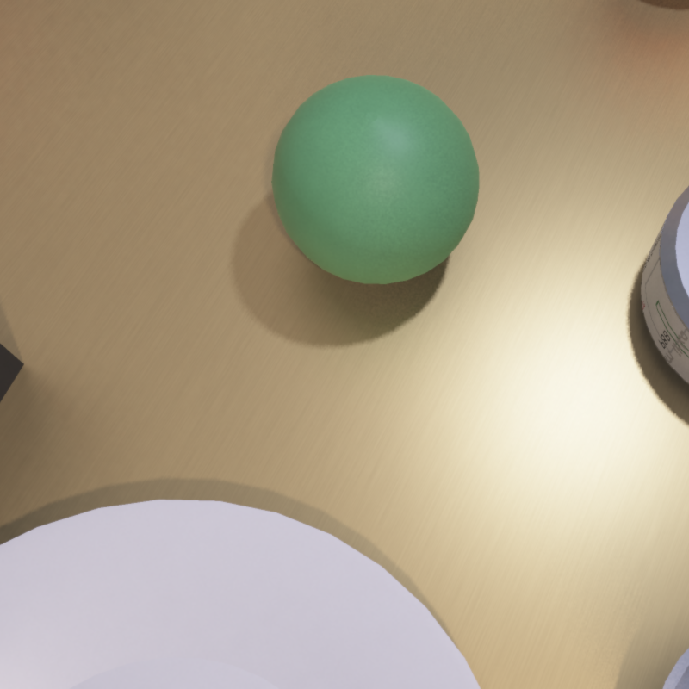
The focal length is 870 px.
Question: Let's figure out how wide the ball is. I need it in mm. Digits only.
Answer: 63

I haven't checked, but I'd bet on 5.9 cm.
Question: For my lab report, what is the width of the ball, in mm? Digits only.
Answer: 63

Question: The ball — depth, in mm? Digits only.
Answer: 249

